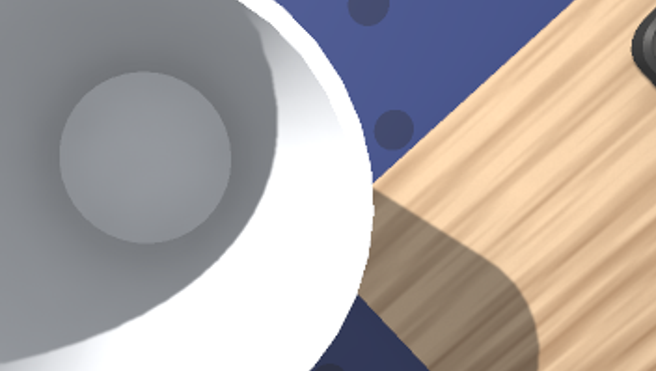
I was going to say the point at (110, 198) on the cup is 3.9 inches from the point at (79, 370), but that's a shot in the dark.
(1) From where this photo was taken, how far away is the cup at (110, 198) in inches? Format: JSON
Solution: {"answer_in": 7.3}
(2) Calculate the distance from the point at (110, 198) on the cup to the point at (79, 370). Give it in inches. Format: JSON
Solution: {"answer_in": 3.1}
